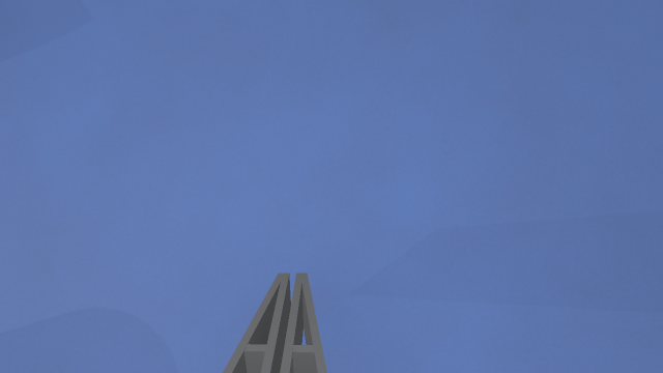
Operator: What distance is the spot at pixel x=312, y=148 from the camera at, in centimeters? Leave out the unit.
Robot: 11.8
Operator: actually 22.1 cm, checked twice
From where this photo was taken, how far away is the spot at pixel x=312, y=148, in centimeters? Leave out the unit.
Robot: 22.1
